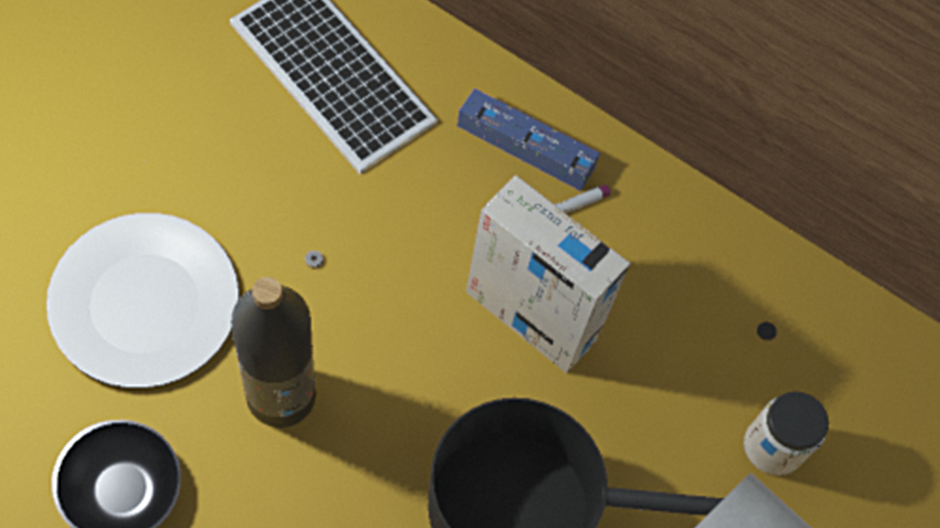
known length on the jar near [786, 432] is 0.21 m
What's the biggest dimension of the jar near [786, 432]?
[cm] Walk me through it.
Real size = 21.0 cm (given)
No estimate is needed, so the answer is 21.0 cm.
